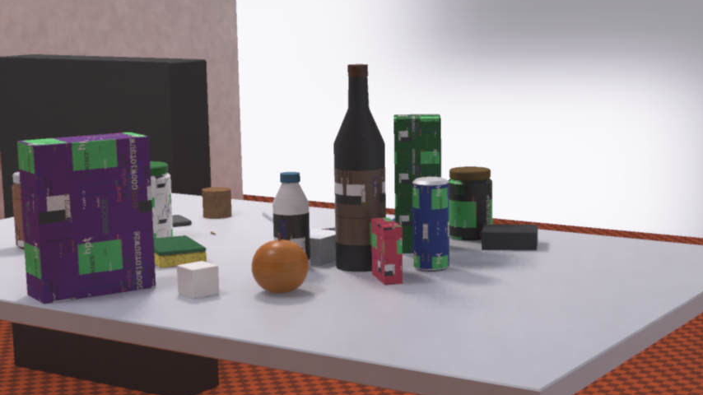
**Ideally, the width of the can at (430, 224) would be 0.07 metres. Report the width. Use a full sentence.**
The width across the can at (430, 224) works out to 0.05 metres.

